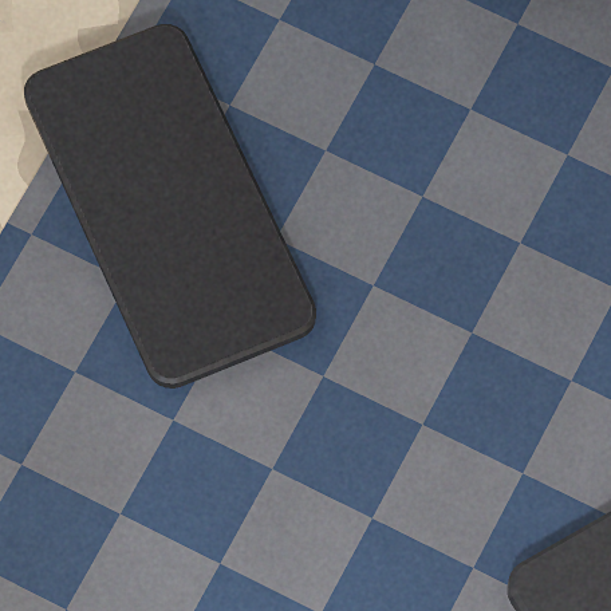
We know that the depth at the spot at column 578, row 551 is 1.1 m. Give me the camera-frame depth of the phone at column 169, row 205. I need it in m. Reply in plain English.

1.1 m.

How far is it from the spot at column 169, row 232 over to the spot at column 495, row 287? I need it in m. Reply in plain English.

It comes to 0.1 m.

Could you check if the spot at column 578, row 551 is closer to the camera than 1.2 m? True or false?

true

